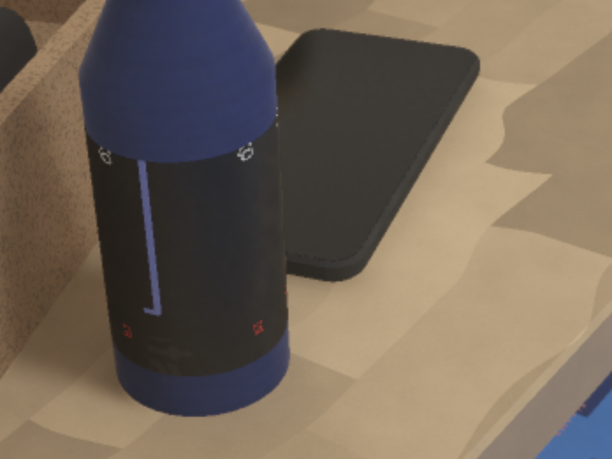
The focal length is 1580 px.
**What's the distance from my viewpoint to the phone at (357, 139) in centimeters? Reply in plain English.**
Maybe 57 centimetres.

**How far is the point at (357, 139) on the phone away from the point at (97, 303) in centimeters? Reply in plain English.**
Just about 12 centimetres.

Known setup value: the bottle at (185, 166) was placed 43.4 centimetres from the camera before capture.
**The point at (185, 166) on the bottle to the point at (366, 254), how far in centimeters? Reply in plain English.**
It comes to 12.3 centimetres.

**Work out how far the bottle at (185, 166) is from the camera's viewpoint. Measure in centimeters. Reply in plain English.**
Based on your figure, 43.4 centimetres.

